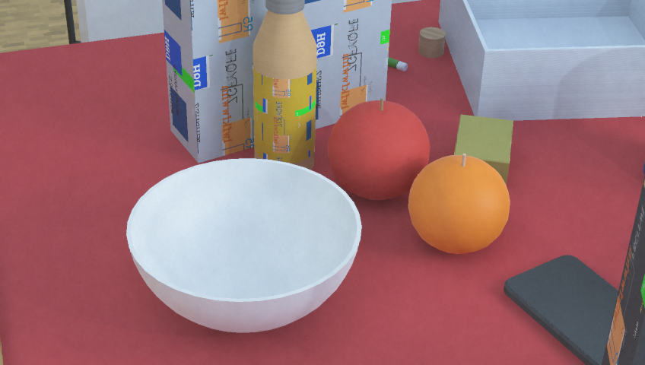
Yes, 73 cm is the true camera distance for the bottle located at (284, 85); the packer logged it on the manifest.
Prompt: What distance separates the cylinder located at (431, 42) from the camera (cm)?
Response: 90.7 cm.

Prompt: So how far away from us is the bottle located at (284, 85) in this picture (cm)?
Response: 73 cm.

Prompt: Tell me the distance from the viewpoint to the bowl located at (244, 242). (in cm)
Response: 70.2 cm.

